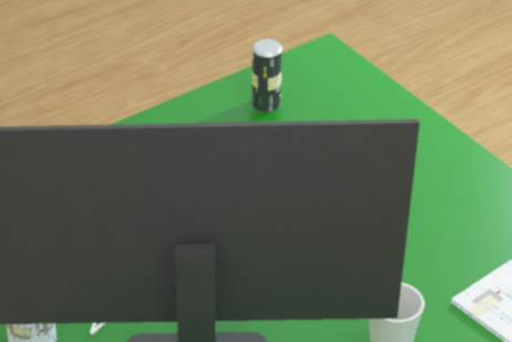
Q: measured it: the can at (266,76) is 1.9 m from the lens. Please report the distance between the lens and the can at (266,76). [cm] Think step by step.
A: Depth = 190.0 cm (as stated)
So the depth is 190.0 cm.
